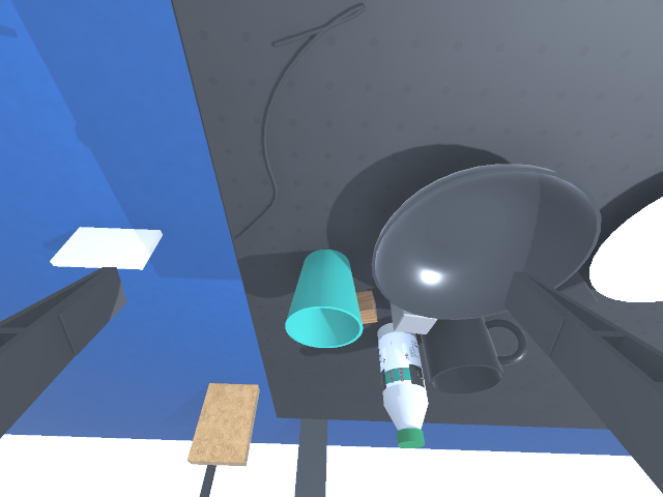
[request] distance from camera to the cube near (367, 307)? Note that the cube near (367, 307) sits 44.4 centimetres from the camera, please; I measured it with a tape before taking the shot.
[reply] 44.4 centimetres
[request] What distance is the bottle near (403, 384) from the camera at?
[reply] 44.7 centimetres
